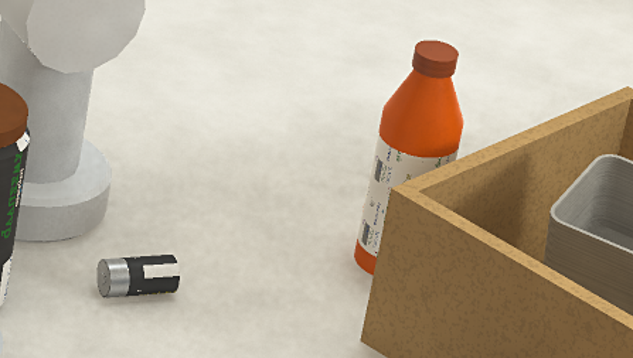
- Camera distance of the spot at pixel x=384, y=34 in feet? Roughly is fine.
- 10 ft.
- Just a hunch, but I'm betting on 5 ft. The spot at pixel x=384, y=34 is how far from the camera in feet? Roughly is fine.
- 10 ft.
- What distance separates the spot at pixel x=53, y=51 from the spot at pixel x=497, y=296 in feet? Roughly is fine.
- 1 ft.
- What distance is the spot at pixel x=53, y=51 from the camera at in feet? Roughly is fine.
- 9 ft.
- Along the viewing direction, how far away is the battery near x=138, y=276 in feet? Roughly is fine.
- 9 ft.
